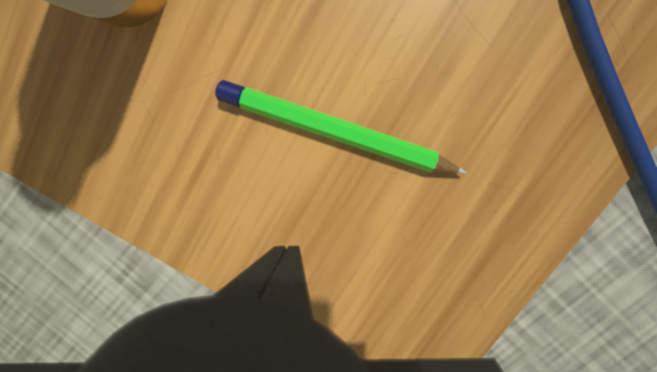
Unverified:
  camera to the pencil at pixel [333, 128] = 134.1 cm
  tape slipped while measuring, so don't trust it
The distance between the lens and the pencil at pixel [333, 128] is 13.6 cm.
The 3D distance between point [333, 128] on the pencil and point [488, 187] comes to 6.9 cm.
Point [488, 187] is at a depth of 14.5 cm.
